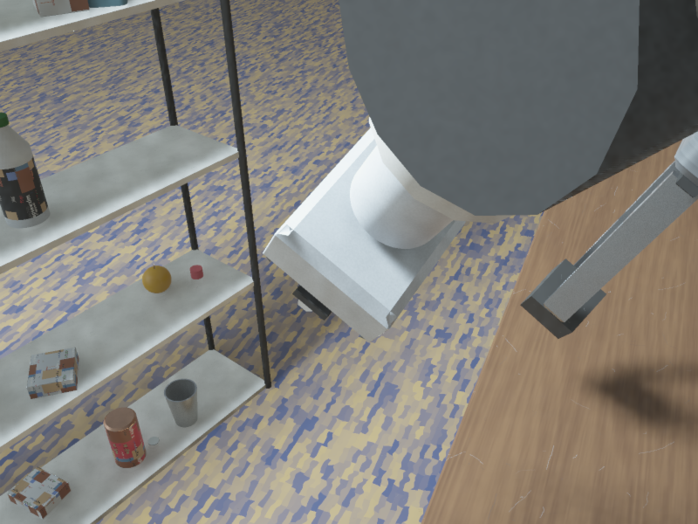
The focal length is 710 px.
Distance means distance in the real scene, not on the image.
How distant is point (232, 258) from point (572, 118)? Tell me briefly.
Just about 206 centimetres.

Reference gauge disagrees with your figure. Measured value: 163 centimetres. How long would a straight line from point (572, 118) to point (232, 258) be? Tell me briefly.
163 centimetres, going by the figure you gave.

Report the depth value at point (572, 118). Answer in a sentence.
The camera is 11 centimetres from point (572, 118).

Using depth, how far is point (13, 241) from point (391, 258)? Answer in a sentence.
It comes to 77 centimetres.

